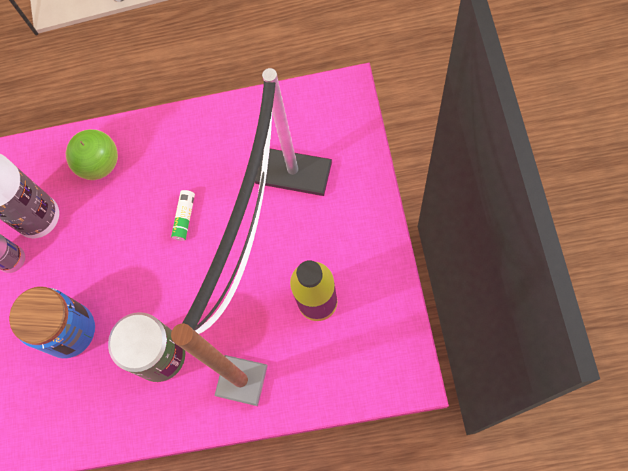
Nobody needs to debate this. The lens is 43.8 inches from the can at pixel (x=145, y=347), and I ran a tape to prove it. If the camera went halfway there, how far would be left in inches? 21.9 inches
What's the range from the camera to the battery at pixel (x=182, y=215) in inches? 50.9 inches
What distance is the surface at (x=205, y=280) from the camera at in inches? 35.2 inches
